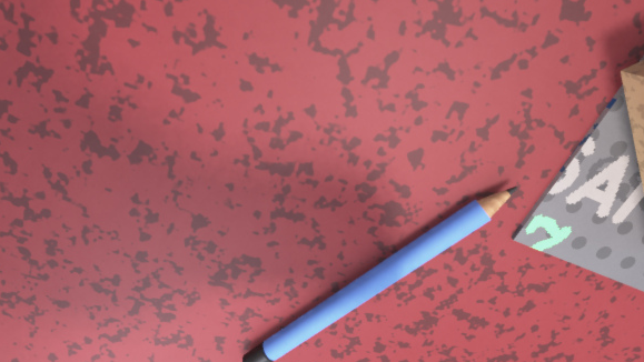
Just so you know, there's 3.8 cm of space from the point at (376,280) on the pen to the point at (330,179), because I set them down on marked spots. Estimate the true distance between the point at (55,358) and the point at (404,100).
15.9 cm

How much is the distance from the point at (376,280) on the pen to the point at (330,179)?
3.8 cm

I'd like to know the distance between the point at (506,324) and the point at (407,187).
7.3 cm

